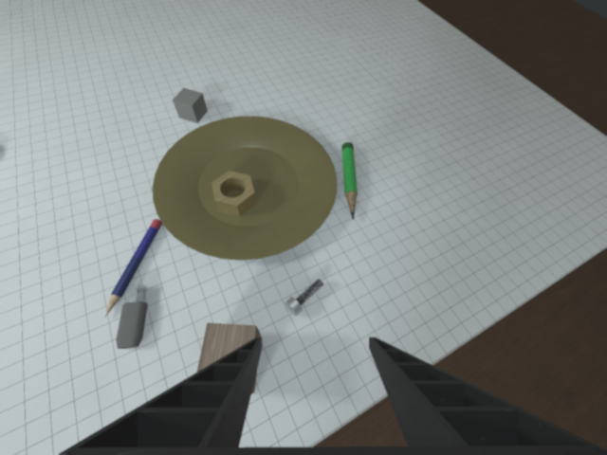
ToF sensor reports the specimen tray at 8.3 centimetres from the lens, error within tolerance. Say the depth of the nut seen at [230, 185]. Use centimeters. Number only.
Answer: 28.1
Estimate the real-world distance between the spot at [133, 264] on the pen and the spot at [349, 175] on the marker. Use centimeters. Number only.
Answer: 22.8
